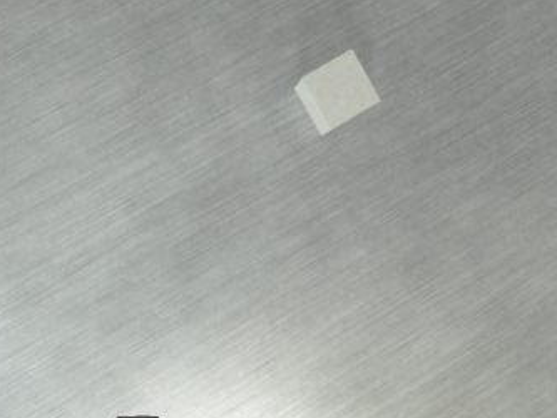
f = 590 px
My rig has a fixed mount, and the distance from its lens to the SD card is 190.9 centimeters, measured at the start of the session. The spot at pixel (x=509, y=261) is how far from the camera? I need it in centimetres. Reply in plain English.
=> Seen from the camera, the spot at pixel (x=509, y=261) lies at a depth of 33.7 centimeters.
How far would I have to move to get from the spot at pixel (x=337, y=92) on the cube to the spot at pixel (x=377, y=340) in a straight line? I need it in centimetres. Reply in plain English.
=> In the real scene, the spot at pixel (x=337, y=92) on the cube and the spot at pixel (x=377, y=340) are separated by 13.9 centimeters, point to point.
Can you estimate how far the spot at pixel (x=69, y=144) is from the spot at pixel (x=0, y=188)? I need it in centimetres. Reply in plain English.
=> As the crow flies, the spot at pixel (x=0, y=188) to the spot at pixel (x=69, y=144) is 4.1 centimeters.
